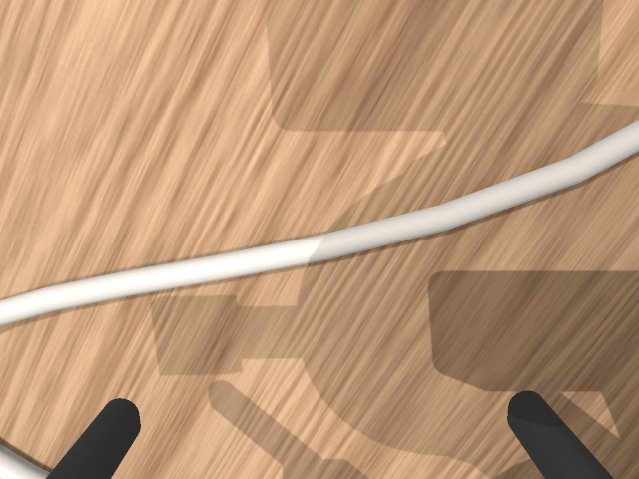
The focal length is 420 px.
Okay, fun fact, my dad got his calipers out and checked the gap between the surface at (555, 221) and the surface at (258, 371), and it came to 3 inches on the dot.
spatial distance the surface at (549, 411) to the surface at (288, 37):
3 inches
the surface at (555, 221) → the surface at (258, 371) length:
3 inches
